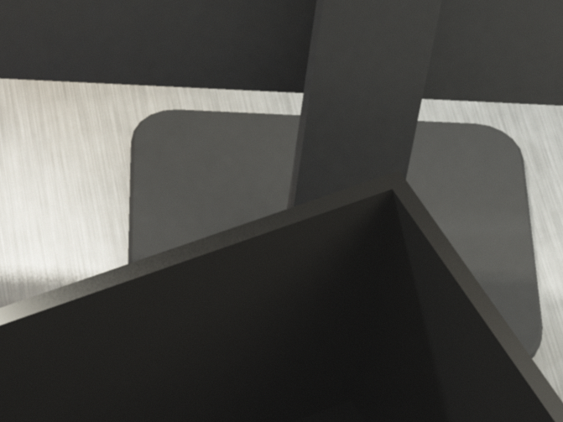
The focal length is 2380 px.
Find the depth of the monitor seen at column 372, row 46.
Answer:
It's 1.132 m away.
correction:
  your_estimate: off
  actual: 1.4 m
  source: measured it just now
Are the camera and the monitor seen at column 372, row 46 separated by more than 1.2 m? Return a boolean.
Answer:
true
